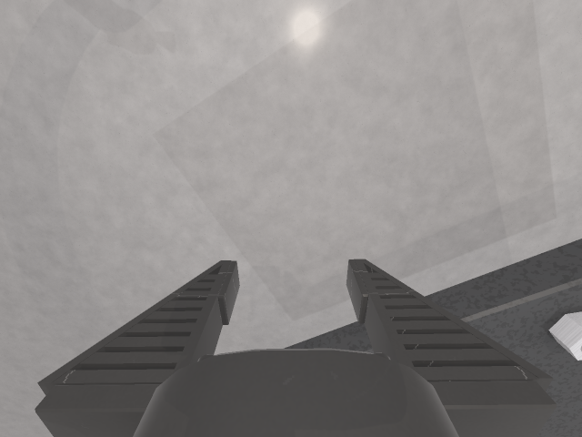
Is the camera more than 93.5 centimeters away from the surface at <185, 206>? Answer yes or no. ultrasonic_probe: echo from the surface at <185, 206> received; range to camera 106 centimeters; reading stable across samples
yes

